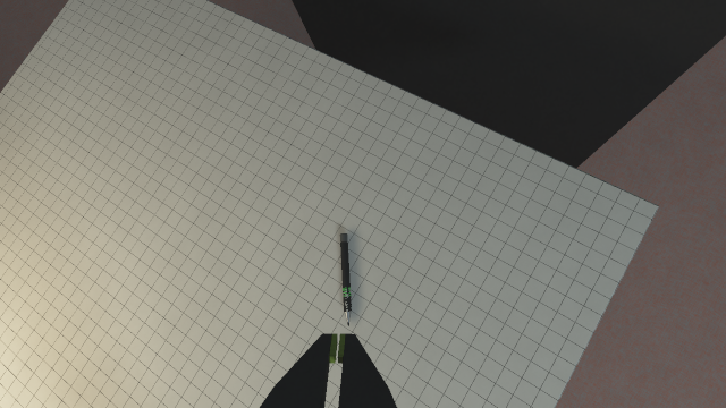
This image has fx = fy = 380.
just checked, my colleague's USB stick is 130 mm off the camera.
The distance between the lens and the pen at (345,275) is 412 mm.
